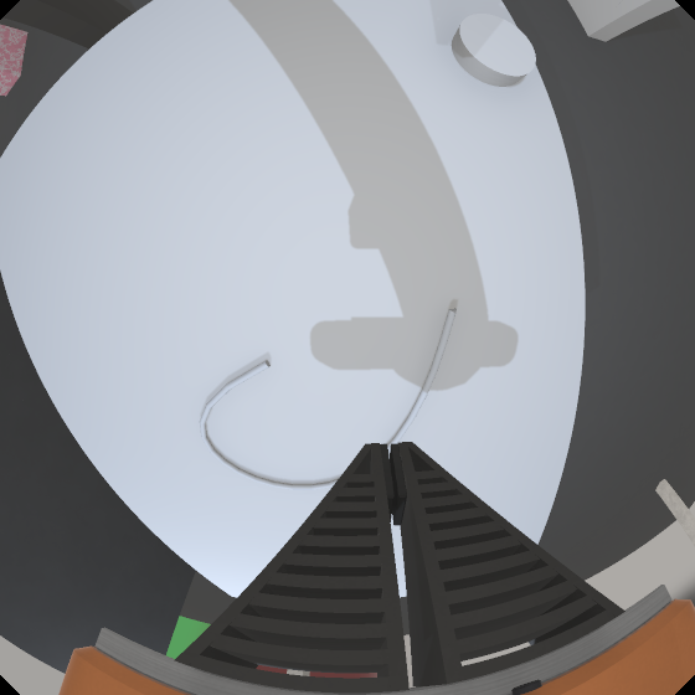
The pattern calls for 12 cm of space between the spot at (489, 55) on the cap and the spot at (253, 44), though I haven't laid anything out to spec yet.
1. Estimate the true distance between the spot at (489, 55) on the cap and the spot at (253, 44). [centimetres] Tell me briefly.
Around 15.7 cm.
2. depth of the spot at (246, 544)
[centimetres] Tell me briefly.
Depth: 32.9 cm.
